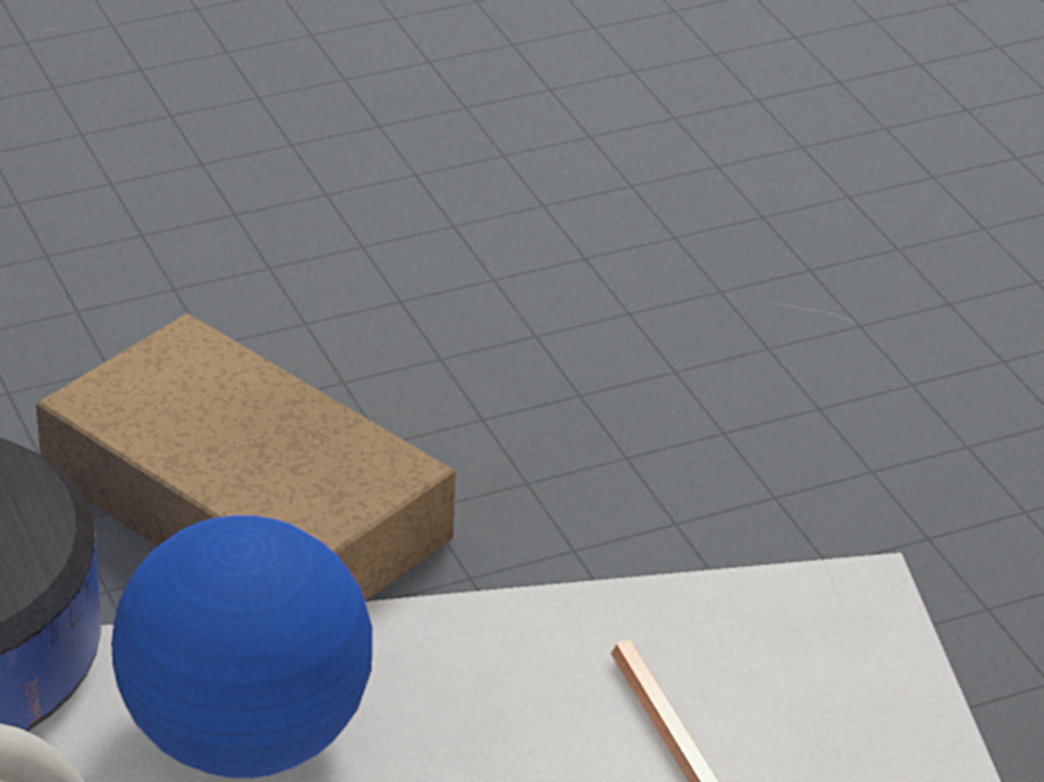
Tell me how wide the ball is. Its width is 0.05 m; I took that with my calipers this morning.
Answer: 0.05 m.
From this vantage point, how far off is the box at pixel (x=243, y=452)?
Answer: 0.615 m.
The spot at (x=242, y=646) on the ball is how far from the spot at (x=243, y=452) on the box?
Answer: 0.088 m.
